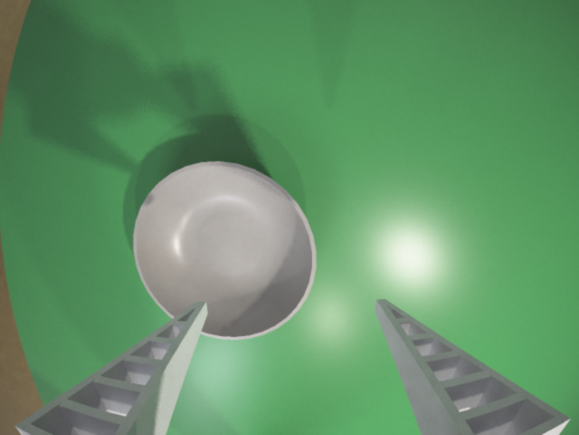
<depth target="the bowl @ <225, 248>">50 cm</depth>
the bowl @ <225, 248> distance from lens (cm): 50
